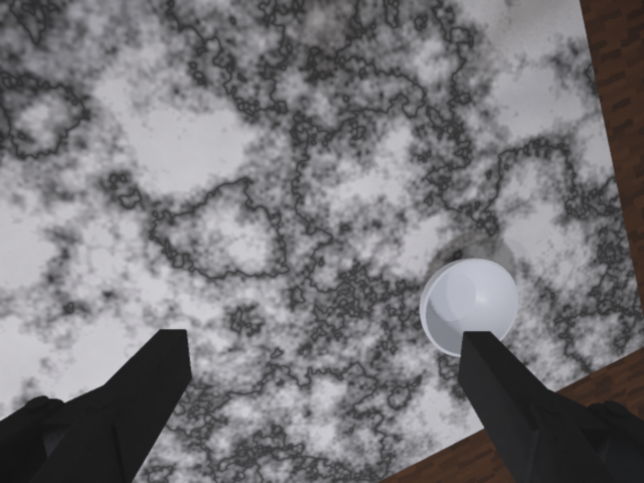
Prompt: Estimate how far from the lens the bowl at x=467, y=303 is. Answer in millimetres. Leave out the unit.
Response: 405

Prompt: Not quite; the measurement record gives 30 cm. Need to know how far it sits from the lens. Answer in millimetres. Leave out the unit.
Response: 300

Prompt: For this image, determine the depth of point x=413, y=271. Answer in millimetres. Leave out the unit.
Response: 290

